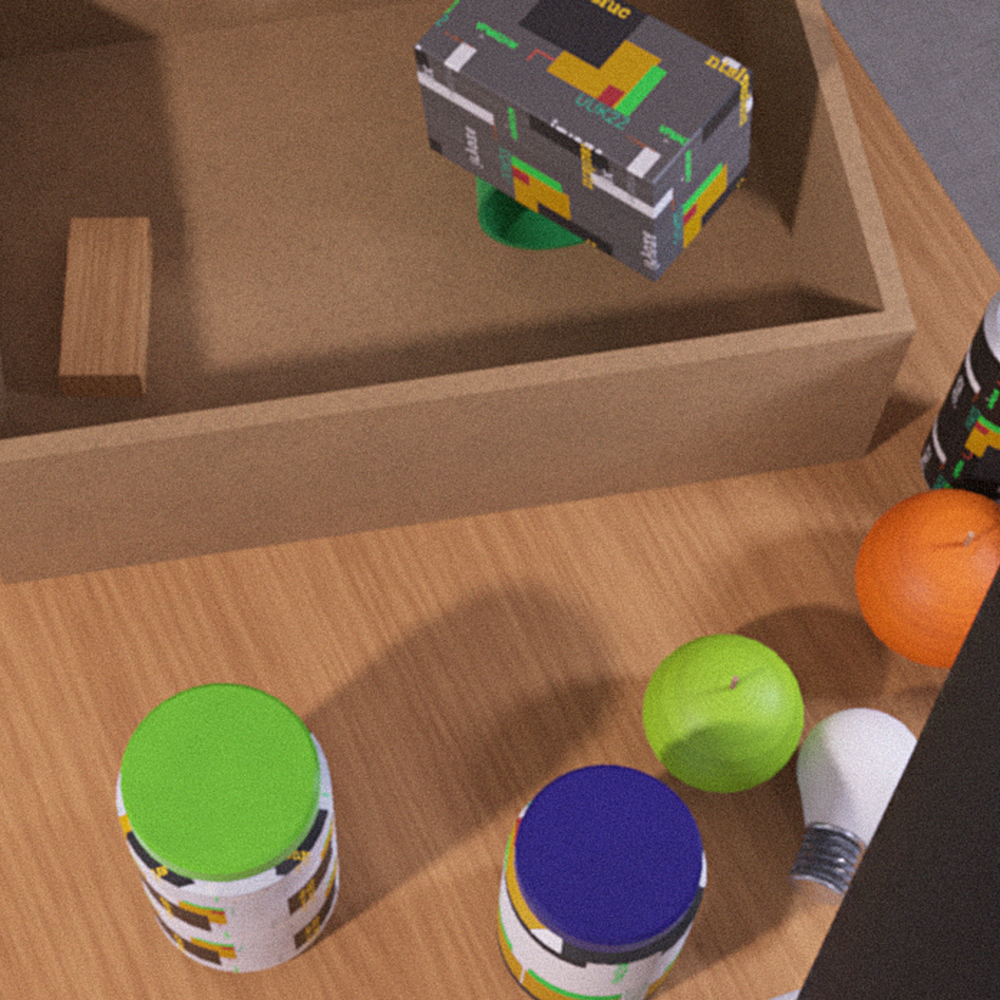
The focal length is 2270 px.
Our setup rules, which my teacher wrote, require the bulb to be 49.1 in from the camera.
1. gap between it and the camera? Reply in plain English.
Depth: 36.8 in.
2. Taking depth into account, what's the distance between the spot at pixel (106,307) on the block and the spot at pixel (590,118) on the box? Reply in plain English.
Estimated: 10.1 in.
